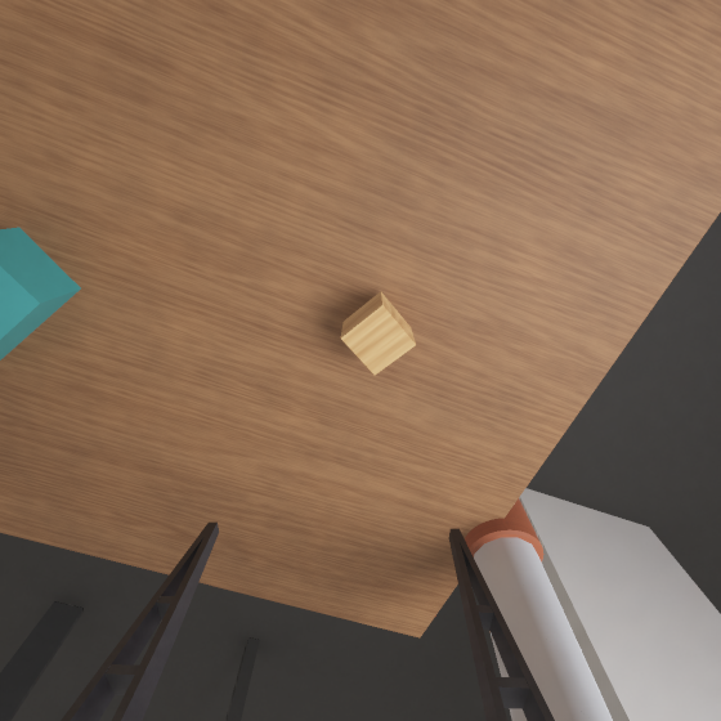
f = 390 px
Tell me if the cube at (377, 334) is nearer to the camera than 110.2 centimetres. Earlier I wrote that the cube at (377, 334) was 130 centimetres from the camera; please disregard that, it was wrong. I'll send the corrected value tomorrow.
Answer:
Yep.
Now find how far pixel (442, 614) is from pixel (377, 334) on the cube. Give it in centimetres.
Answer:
198.2 centimetres.
